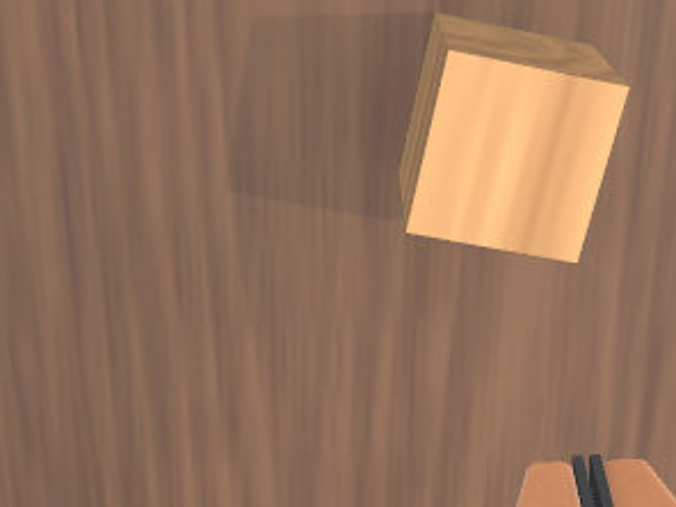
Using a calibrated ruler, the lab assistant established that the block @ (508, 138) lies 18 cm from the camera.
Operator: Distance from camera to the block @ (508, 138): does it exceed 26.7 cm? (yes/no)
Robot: no
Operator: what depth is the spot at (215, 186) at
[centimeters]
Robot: 21.7 cm from the camera.
